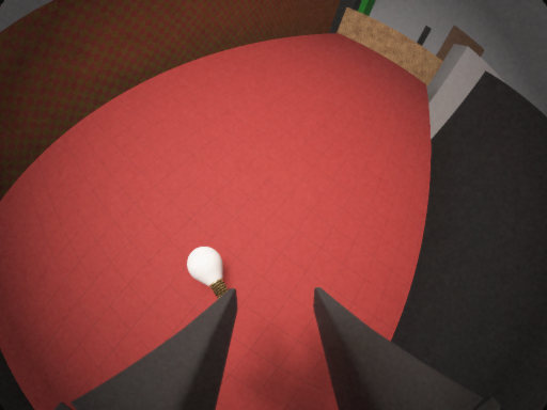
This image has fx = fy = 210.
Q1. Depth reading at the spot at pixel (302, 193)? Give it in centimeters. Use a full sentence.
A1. The spot at pixel (302, 193) has a depth from the camera of 29.7 cm.

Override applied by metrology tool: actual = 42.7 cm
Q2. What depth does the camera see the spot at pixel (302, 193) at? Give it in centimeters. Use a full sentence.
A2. The distance from the camera to the spot at pixel (302, 193) is 42.7 cm.

